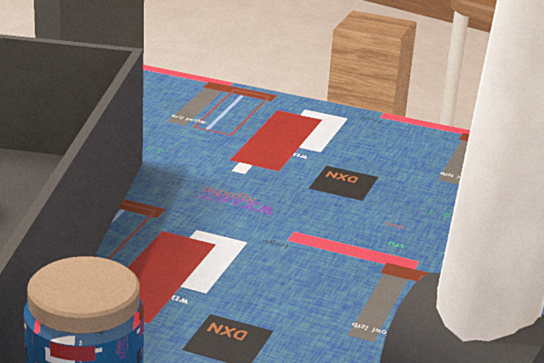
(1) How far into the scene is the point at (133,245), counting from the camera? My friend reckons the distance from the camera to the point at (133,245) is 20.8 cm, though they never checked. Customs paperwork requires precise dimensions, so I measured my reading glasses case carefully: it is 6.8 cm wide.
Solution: It's 105.3 cm away.
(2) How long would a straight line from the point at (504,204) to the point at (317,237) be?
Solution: 39.5 cm
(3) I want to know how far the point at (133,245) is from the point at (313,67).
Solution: Roughly 218.9 cm.
